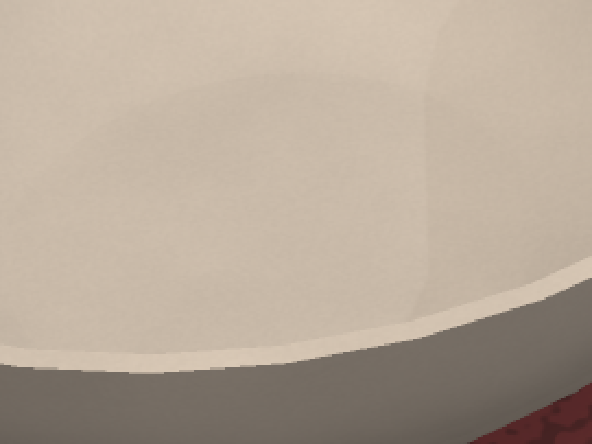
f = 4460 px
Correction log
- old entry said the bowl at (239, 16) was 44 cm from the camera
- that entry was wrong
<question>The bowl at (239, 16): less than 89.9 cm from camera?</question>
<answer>Yep.</answer>
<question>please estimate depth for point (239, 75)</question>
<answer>Roughly 59.6 cm.</answer>
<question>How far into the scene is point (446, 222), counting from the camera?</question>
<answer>Roughly 56.9 cm.</answer>
